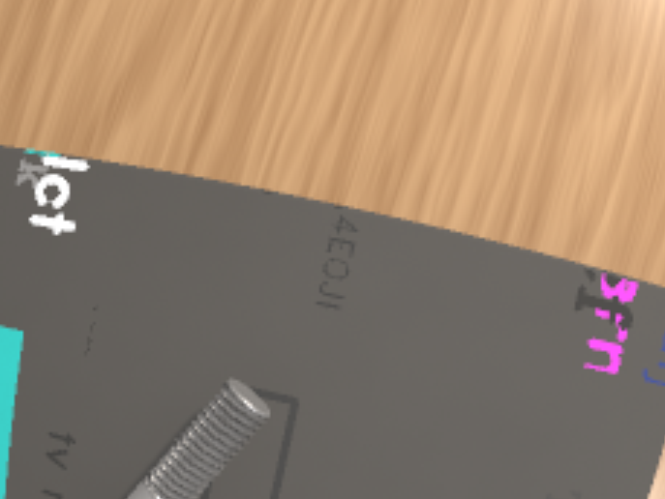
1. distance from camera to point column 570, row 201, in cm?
roughly 16 centimetres
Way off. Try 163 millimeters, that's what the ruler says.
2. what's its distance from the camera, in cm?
16.3 centimetres
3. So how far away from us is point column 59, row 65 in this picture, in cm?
roughly 16.5 centimetres
